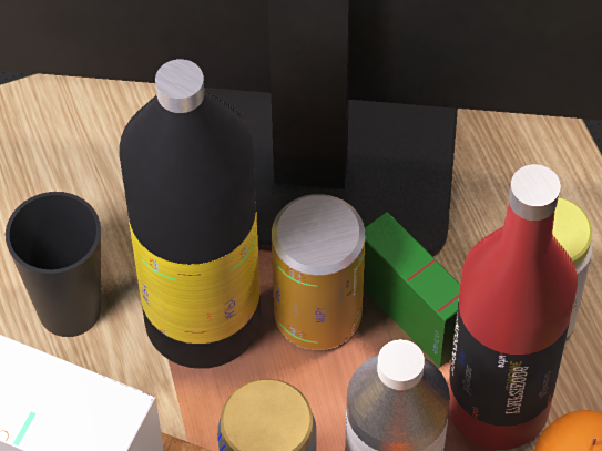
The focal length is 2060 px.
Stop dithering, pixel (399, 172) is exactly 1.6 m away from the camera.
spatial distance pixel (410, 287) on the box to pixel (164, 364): 0.2 m.
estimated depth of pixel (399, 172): 1.6 m.
